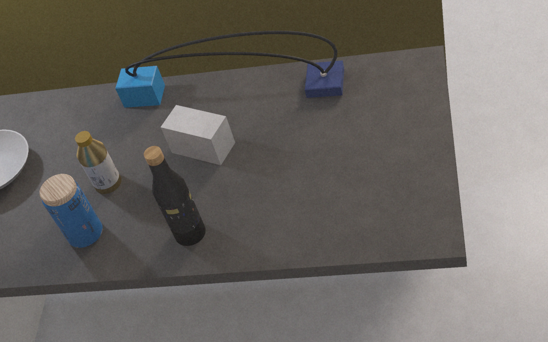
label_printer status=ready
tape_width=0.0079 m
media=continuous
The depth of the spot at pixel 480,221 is 2.51 m.
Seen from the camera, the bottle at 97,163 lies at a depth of 1.65 m.
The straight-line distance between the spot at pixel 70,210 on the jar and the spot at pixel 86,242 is 0.1 m.
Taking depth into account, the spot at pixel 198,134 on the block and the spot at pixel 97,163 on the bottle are 0.2 m apart.
